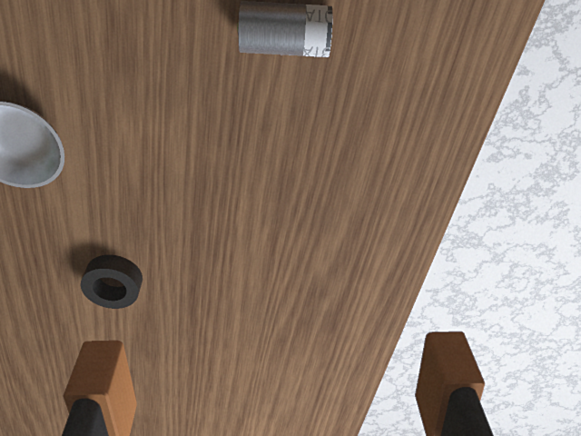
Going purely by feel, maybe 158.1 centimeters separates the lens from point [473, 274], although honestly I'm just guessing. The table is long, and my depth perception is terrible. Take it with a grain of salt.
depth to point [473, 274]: 139.8 centimeters
